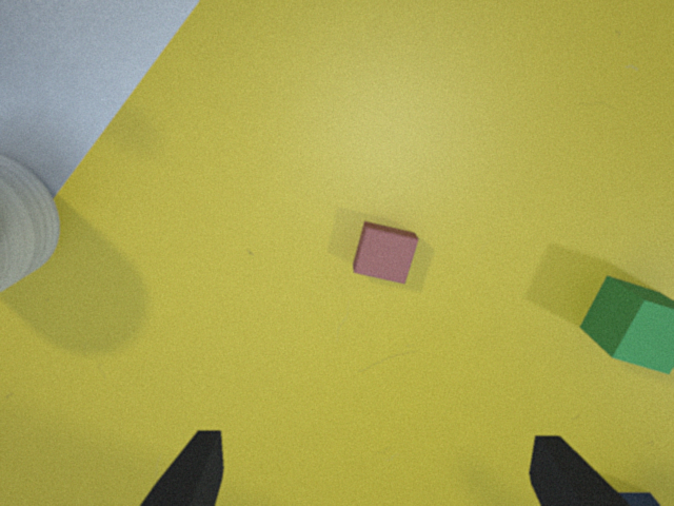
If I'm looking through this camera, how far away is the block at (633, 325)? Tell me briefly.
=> Its depth is about 0.193 m.
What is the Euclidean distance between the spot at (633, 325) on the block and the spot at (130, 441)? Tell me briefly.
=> Straight line: 0.233 m.
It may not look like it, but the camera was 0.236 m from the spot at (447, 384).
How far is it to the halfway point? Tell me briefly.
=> That comes to 0.118 m.
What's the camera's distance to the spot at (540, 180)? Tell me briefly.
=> 0.205 m from the camera.
